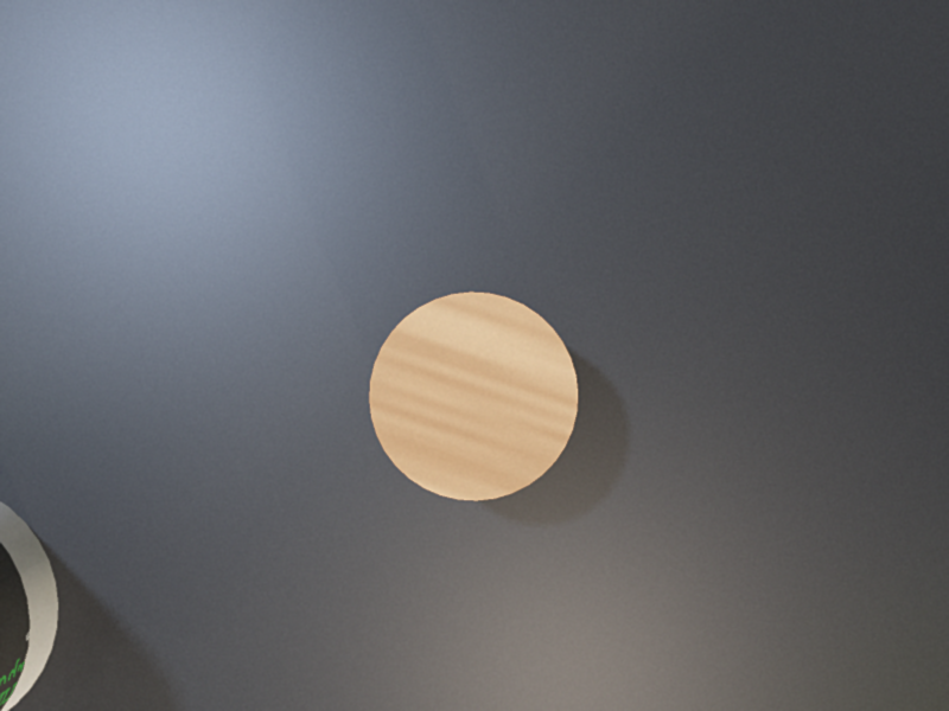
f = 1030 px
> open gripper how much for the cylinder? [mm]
About 39 mm.
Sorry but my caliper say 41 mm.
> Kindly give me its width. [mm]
41 mm.
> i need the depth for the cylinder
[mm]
About 205 mm.
